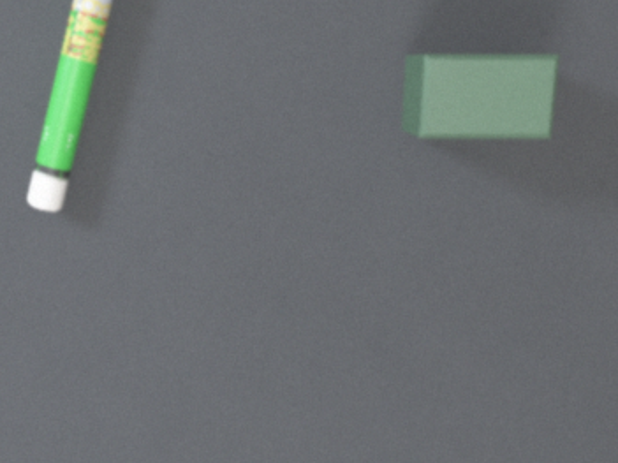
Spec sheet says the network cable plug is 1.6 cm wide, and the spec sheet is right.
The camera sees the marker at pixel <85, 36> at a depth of 23.8 cm.
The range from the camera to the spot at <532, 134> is 23.3 cm.
